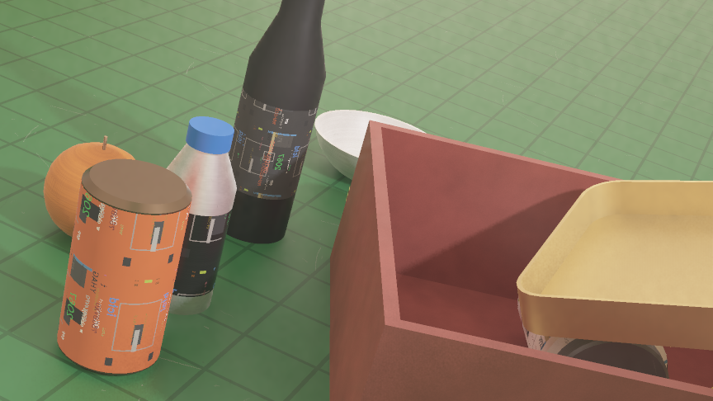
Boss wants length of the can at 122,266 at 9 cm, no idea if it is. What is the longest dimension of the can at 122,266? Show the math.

Depth ≈ 70.3 cm
Endpoints: (99, 374), (142, 161)
Size in pixels = √((142 - 99)² + (374 - 161)²) = 217 px
Focal length ≈ 1150 px
Physical size = depth · size in pixels / focal length = 70.3 · 217 / 1150 = 13.3 cm
